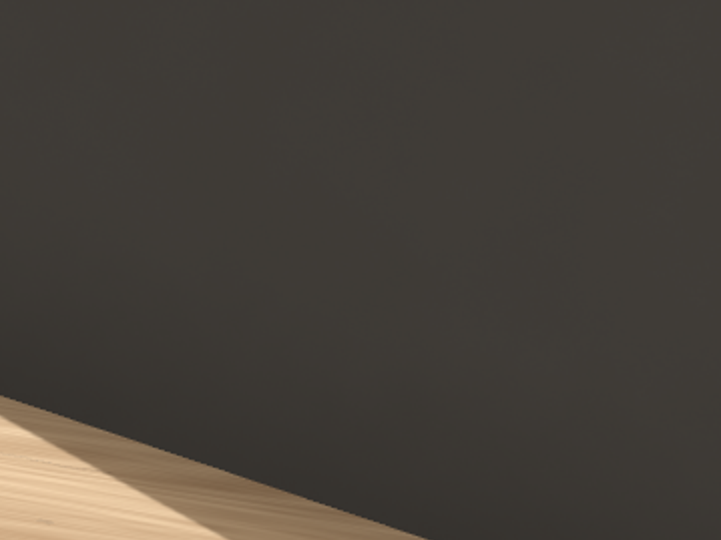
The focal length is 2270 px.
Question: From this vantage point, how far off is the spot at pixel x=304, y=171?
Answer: 42.6 cm.

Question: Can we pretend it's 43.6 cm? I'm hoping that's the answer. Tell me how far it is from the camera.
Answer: 42.6 cm.

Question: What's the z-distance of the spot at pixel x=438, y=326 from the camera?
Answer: 42.4 cm.

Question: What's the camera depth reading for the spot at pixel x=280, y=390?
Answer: 43.1 cm.

